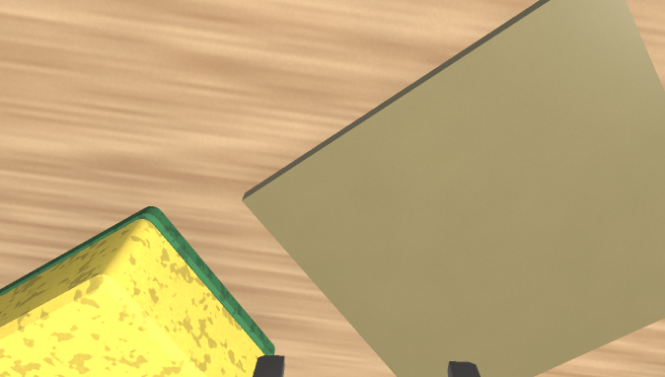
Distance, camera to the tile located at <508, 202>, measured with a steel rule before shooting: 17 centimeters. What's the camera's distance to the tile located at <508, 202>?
17 centimeters
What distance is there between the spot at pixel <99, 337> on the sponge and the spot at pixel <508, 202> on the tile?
Approximately 13.5 centimeters
